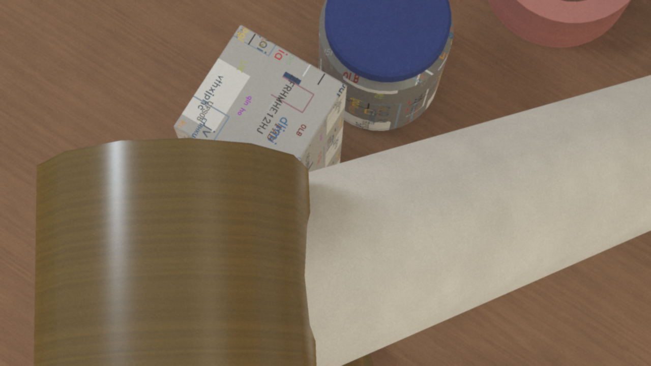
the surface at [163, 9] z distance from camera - 840 mm
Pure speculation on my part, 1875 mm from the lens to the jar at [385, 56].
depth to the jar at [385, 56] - 713 mm
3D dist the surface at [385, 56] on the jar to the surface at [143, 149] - 361 mm
